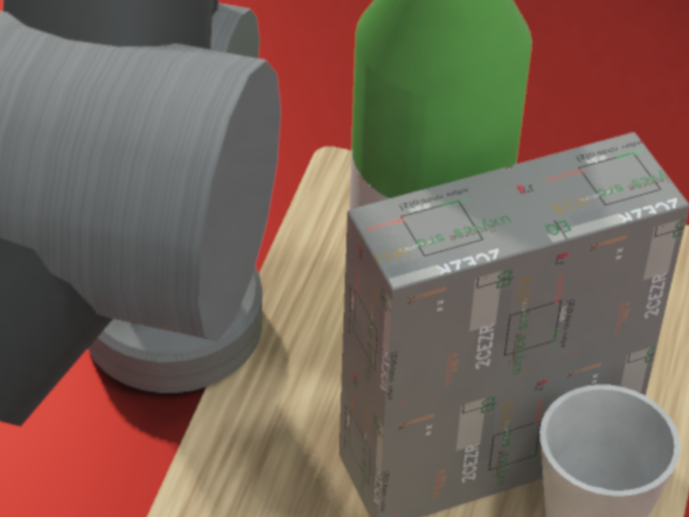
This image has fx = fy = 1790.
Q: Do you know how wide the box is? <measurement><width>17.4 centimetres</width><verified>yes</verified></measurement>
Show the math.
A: Physical span ~ 17.4 cm (from the question)
There's nothing to calculate: the width is 17.4 cm.
